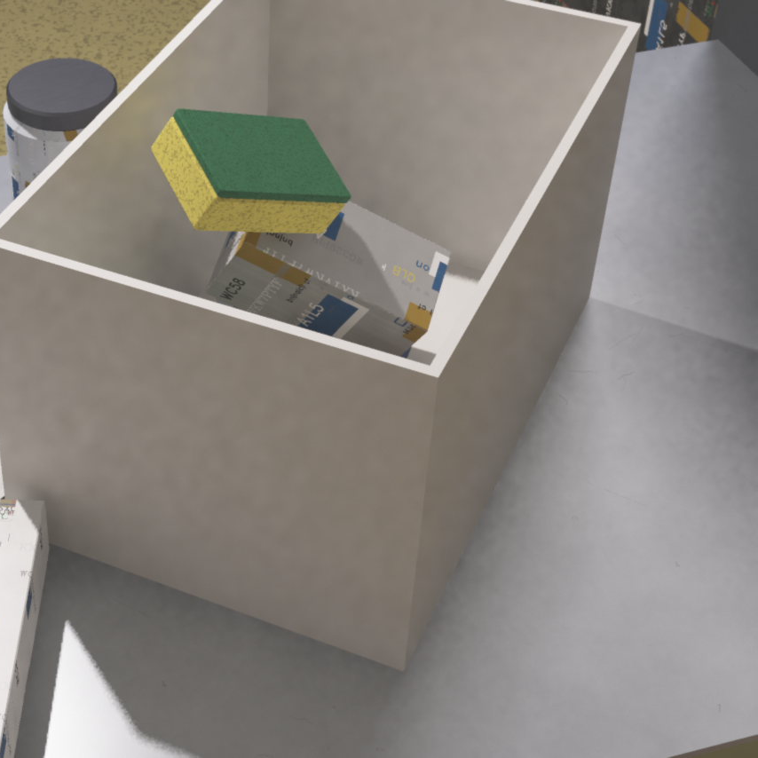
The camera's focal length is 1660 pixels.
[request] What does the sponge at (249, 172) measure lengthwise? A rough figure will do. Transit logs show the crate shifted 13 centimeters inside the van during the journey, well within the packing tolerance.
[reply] 11 centimeters
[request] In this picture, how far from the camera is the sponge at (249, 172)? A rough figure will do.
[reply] 95 centimeters
